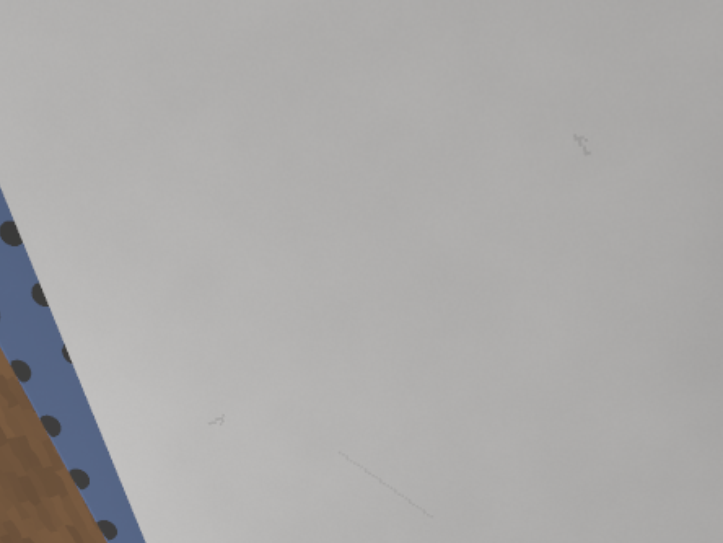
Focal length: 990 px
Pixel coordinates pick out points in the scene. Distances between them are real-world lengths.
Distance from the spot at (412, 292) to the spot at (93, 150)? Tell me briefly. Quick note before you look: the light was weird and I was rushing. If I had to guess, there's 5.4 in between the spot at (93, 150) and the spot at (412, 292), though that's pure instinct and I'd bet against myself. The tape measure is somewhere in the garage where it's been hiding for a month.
About 3.1 in, straight-line.
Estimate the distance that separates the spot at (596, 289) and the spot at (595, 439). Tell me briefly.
Straight line: 1.5 in.
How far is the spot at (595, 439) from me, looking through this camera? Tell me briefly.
Approximately 9.1 in.
